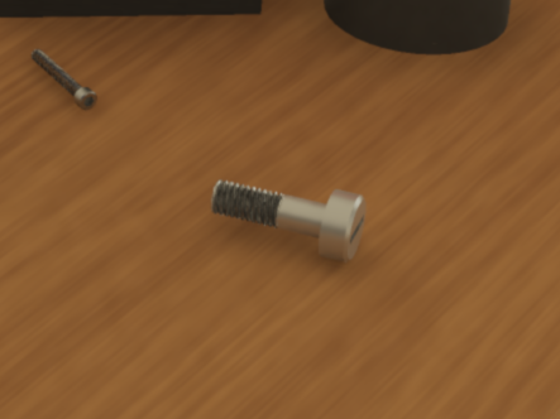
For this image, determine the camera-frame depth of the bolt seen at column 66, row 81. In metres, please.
0.83 m
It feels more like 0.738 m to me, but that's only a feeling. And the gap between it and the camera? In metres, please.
0.83 m
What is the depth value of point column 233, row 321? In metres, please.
0.738 m
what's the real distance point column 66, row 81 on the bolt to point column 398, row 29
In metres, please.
0.109 m
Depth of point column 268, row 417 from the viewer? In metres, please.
0.703 m
